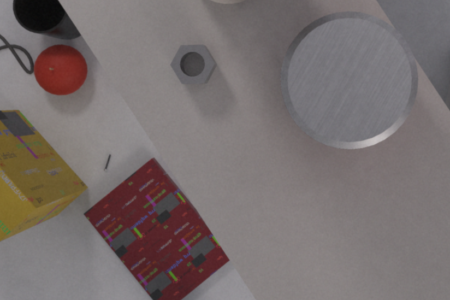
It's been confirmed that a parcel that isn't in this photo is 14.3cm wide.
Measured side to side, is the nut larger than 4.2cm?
no
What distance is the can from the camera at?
approximately 39.4cm
